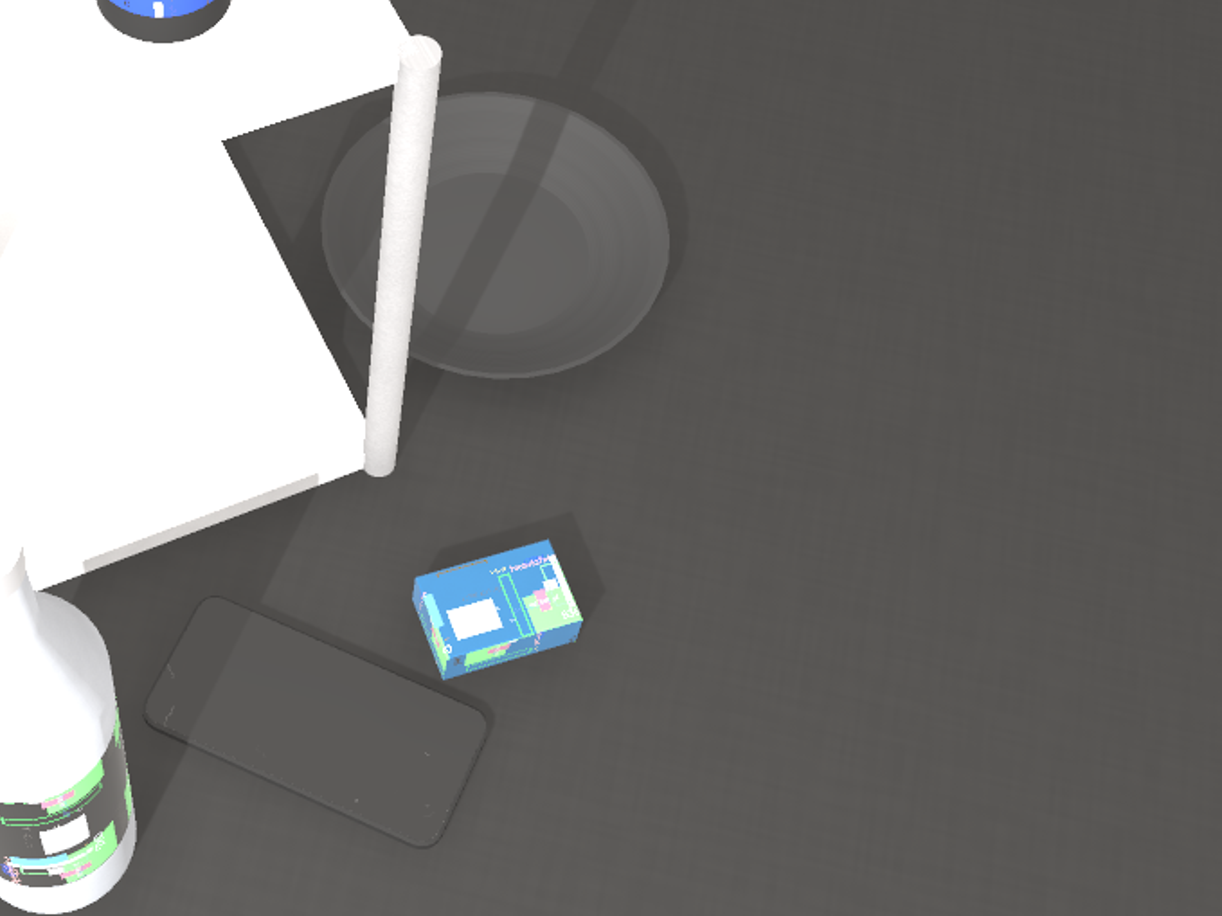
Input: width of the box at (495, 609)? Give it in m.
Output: 0.051
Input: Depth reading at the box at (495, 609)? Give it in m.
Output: 1
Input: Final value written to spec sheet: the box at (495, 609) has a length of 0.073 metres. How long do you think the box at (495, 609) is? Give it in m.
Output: 0.073
